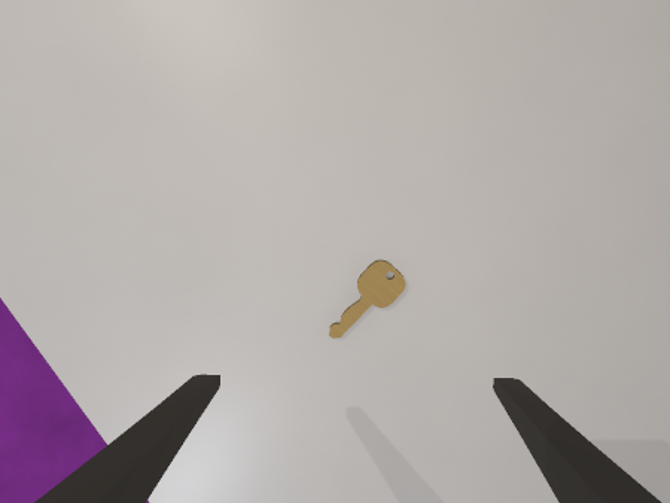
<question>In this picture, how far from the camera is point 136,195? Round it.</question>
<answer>Close to 17 centimeters.</answer>
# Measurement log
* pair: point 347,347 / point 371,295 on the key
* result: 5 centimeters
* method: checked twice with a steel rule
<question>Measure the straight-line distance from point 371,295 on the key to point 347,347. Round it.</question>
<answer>I get 5 centimeters.</answer>
